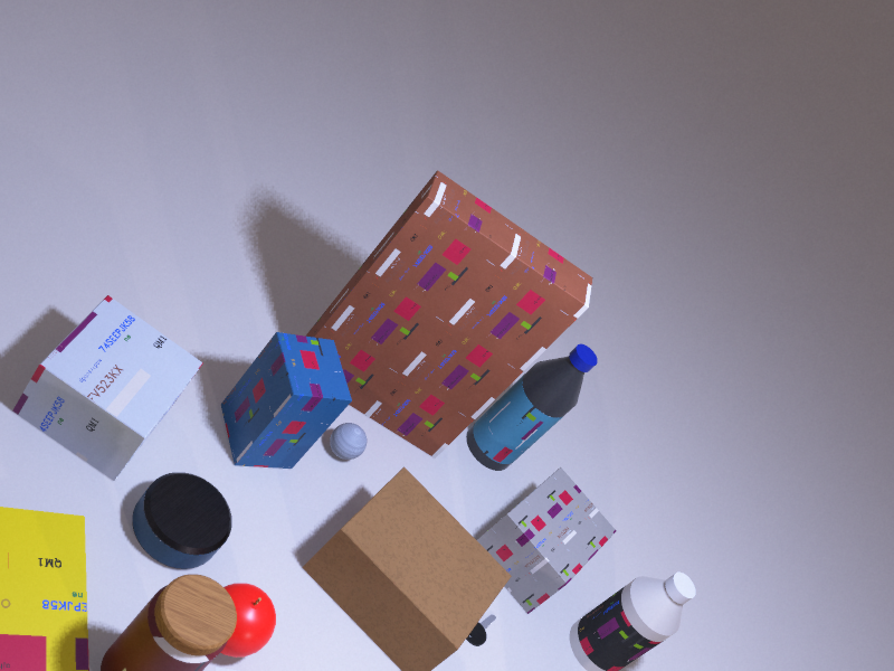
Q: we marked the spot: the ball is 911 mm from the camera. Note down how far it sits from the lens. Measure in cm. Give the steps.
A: Distance = 91.1 cm (as stated)
There's nothing to calculate: the depth is 91.1 cm.
